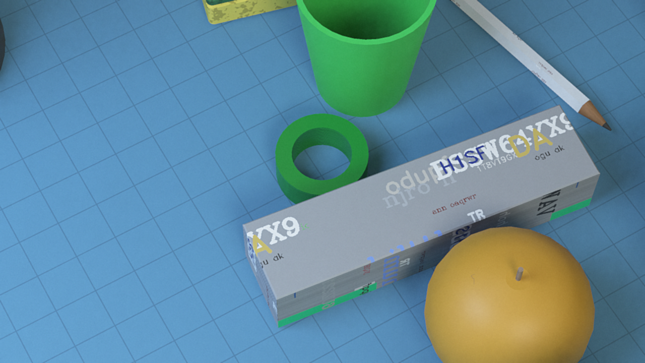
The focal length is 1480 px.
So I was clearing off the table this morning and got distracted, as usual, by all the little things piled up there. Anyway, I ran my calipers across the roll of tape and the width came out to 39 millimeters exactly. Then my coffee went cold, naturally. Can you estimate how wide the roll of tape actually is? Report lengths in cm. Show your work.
Actual span = 3.9 cm (as stated)
There's nothing to calculate: the width is 3.9 cm.
